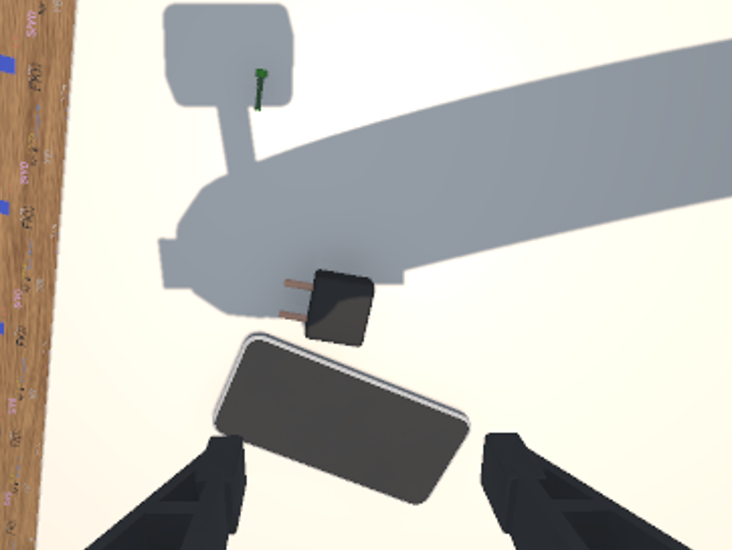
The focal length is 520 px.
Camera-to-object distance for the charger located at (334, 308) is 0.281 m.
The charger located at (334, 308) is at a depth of 0.281 m.
